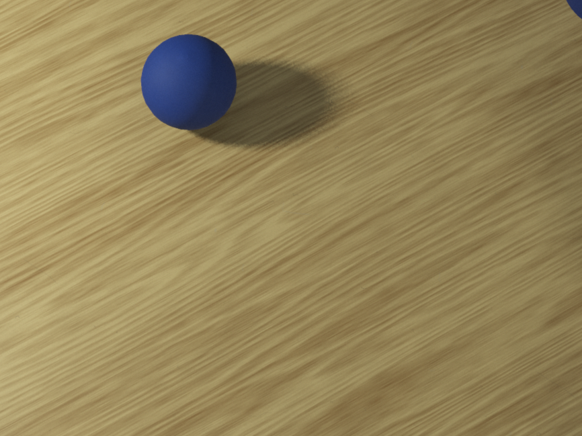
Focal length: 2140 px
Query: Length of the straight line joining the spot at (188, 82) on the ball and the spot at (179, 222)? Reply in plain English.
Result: The distance is about 2.5 inches.
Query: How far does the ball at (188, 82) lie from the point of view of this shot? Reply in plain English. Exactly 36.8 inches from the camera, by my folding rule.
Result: I'll go with the given 36.8 inches.
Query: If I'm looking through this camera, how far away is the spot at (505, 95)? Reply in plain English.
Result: The depth is 38.4 inches.
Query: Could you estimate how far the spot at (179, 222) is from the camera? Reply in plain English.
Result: 37.3 inches from the camera.
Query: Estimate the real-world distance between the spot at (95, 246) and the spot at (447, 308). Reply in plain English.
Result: I get 6.2 inches.
